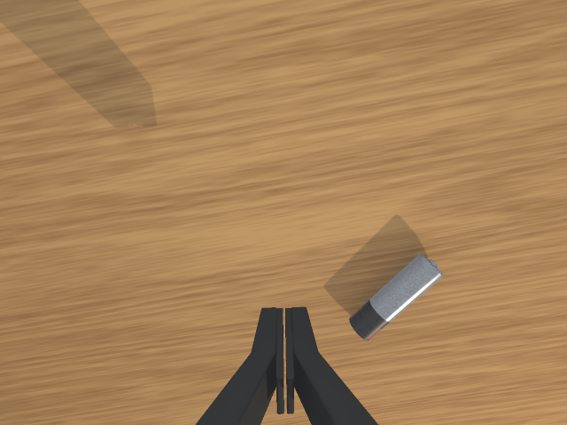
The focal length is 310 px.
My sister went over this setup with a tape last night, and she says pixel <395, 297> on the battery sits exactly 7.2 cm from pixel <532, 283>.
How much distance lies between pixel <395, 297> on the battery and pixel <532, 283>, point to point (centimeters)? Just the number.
7.2

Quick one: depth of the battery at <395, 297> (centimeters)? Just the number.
13.3

